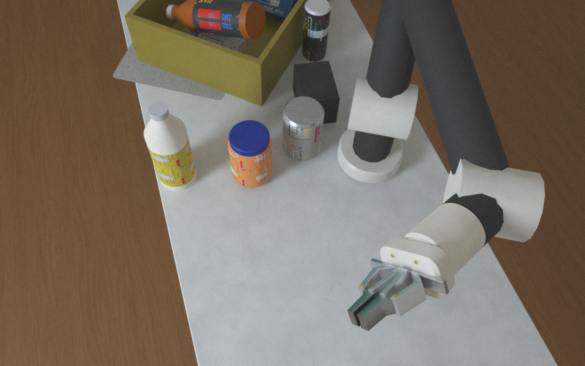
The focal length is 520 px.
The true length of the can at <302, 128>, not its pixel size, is 123 millimeters.
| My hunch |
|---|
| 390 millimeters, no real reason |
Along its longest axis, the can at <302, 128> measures 123 millimeters.
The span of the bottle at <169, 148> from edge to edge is 67 millimeters.
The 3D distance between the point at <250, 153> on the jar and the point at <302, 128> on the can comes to 107 millimeters.
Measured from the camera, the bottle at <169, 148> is 843 millimeters away.
